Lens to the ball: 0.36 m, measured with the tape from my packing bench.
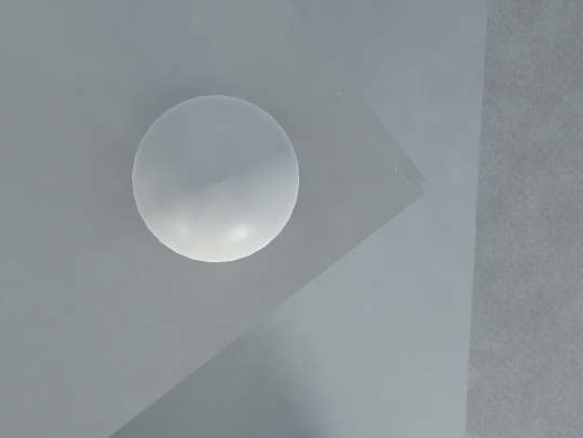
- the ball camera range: 0.36 m
